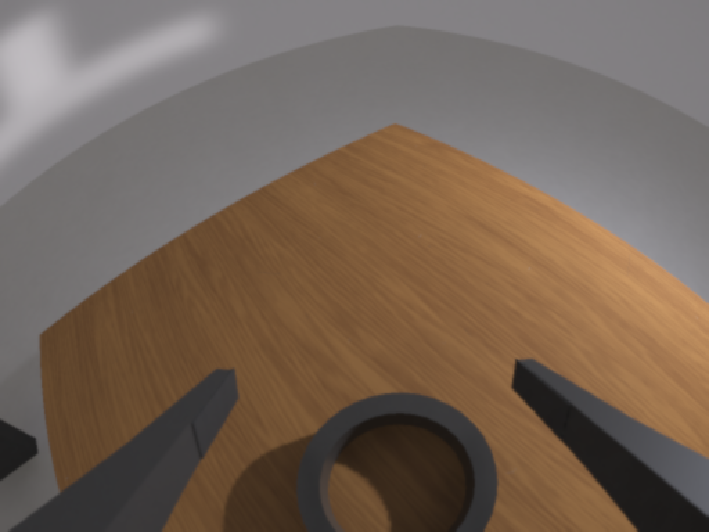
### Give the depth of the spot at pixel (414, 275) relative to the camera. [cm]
25.8

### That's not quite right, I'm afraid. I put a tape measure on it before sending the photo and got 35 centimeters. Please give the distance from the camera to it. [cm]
35

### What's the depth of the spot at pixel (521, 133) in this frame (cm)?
249.9

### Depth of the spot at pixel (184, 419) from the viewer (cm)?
10.8

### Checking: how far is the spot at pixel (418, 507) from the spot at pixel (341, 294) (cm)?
21.2

